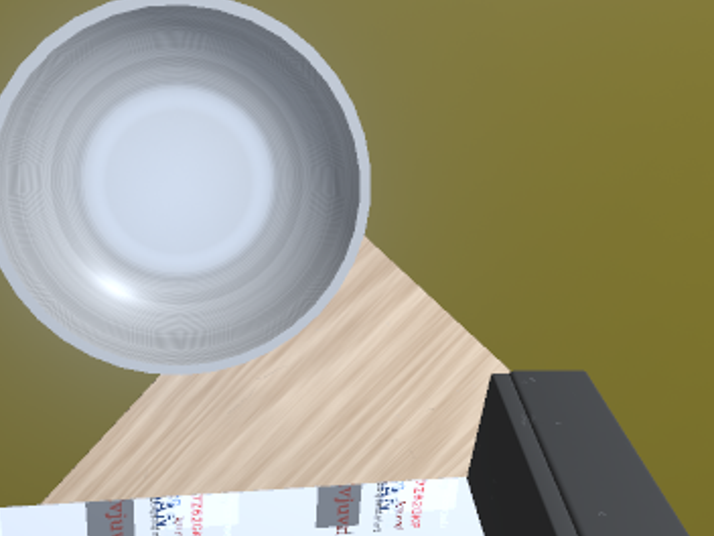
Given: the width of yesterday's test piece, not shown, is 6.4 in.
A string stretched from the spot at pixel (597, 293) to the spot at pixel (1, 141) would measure 7.6 in.
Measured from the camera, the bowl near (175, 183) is 8.6 in away.
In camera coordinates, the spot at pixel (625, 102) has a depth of 9.9 in.
